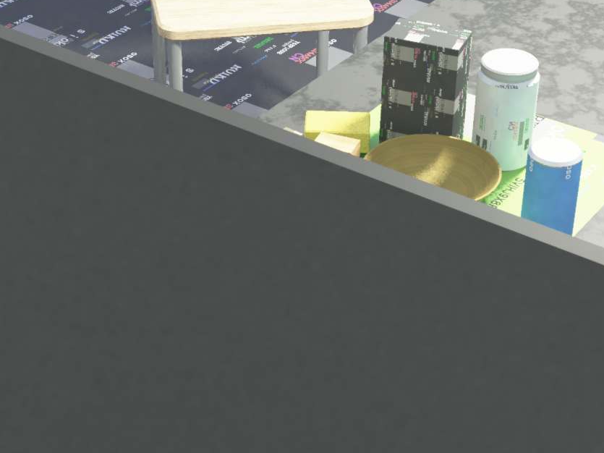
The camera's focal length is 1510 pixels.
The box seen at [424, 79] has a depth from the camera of 6.5 ft.
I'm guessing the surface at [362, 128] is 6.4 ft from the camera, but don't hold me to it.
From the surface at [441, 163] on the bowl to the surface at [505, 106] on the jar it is 0.4 ft.
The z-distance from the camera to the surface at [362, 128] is 6.7 ft.
